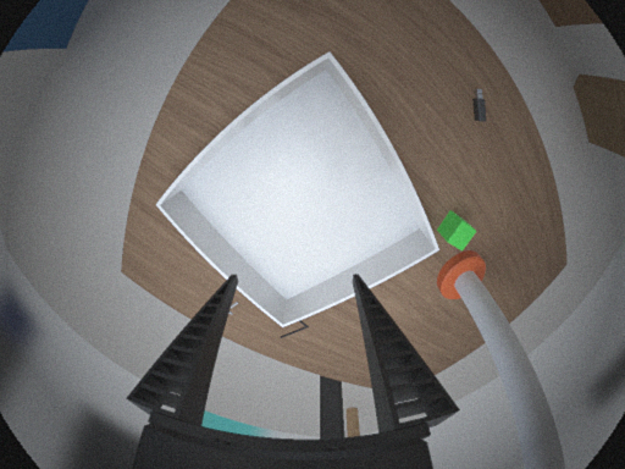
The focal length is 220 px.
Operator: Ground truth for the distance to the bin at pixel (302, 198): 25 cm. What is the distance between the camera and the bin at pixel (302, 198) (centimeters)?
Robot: 25 centimeters
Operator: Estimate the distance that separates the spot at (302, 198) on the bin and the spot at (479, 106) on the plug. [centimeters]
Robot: 24 centimeters
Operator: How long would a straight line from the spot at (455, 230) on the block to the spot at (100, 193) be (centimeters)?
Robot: 156.6 centimeters
